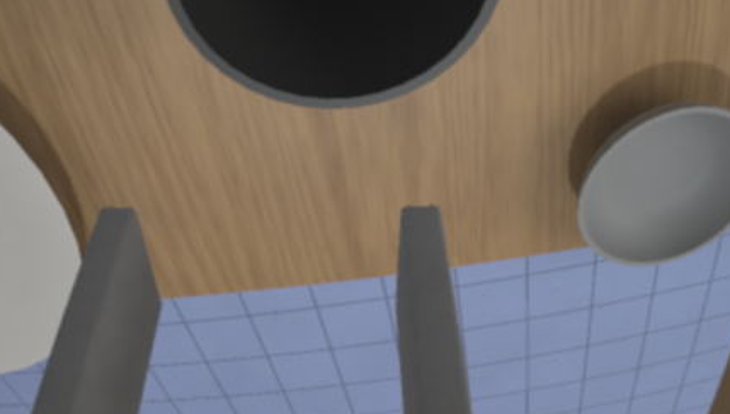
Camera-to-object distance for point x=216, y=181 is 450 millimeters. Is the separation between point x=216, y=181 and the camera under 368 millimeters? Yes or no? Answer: no
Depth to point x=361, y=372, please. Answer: 597 millimeters
